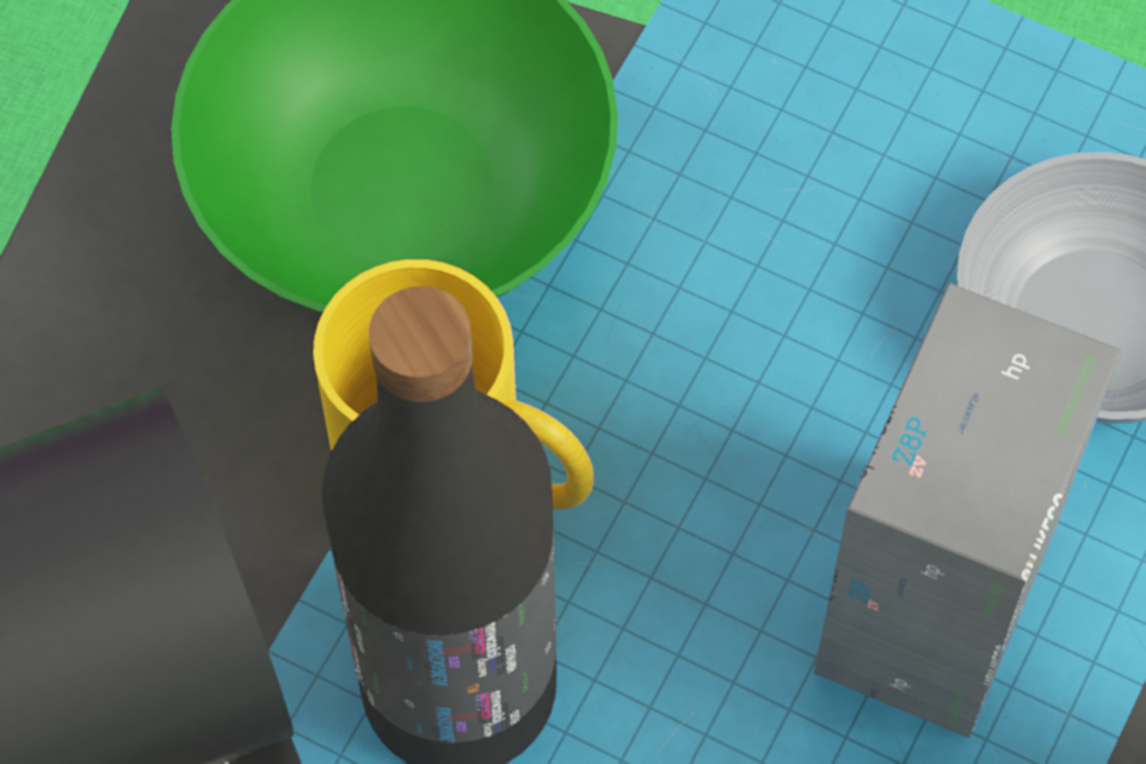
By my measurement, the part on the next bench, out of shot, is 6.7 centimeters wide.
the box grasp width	7 centimeters
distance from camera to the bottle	94 centimeters
